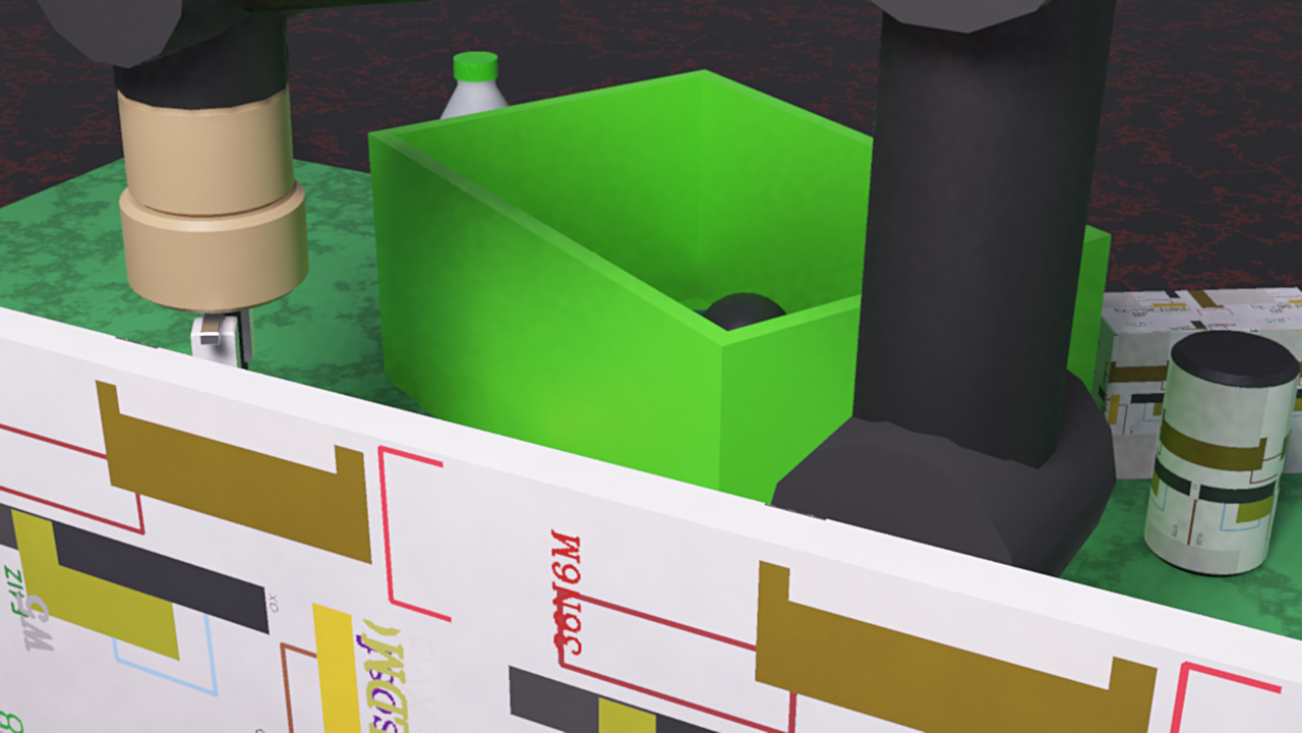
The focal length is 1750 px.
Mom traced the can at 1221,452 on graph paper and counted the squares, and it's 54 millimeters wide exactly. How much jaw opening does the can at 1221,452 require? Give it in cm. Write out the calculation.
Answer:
Actual size = 5.4 cm, as given
So the width is 5.4 cm.
